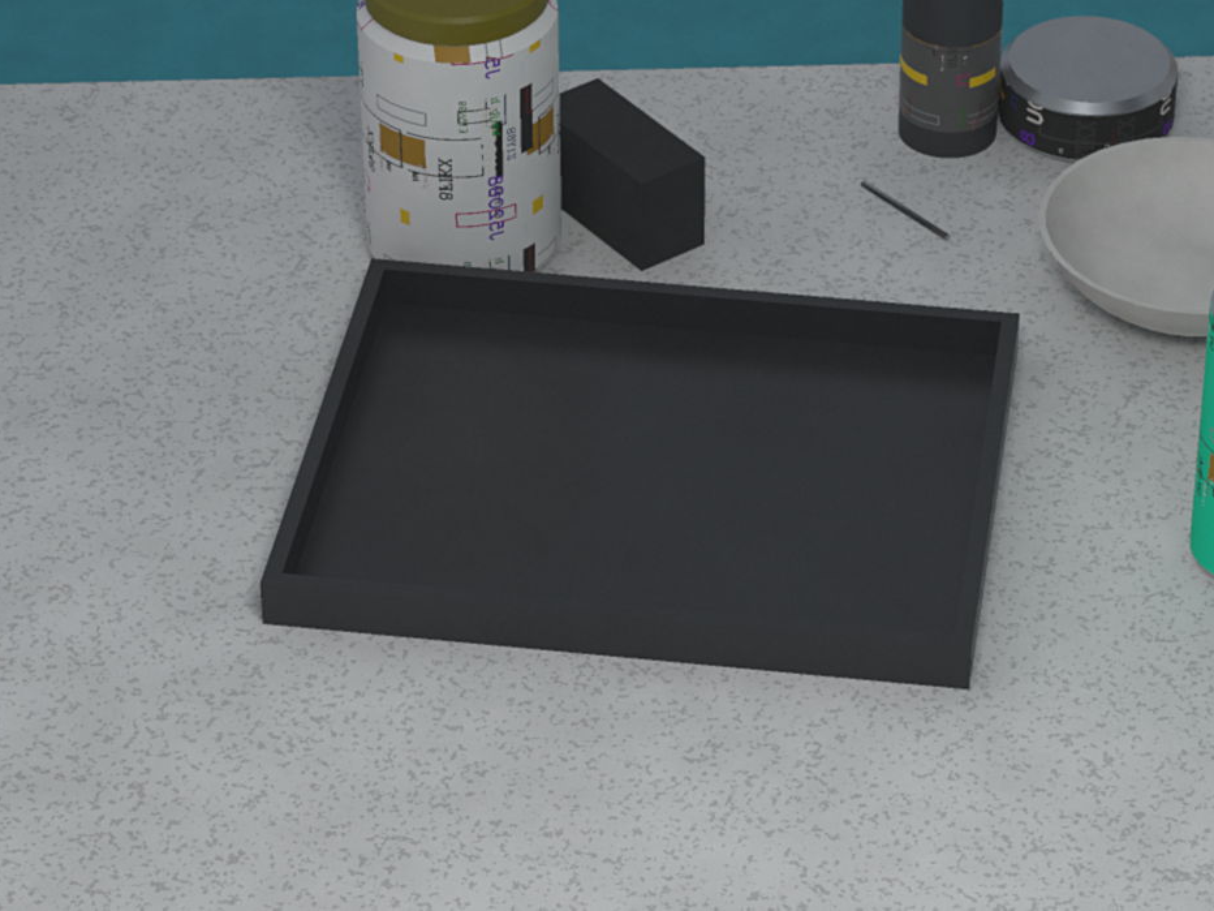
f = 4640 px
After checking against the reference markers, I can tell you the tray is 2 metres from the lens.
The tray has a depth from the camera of 2 metres.
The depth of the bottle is 2.2 metres.
